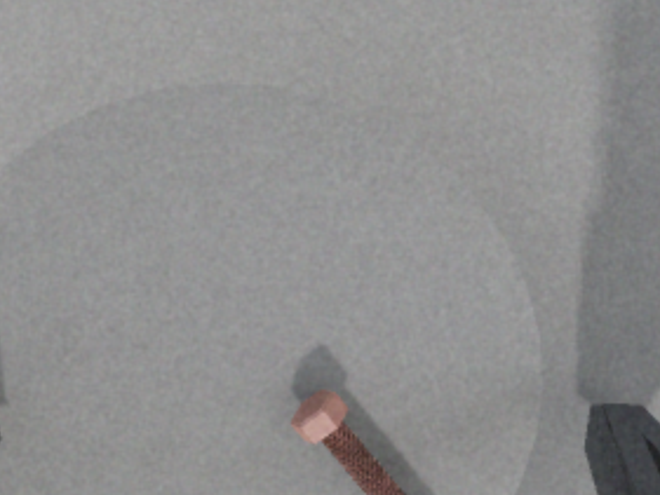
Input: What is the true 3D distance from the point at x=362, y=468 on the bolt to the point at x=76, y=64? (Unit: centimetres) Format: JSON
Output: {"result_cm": 6.1}
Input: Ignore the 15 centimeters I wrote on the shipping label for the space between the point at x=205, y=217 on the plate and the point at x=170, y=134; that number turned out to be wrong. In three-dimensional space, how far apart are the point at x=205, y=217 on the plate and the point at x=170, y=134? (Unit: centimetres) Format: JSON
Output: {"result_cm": 1.1}
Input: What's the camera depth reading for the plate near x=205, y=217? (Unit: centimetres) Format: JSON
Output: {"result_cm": 11.5}
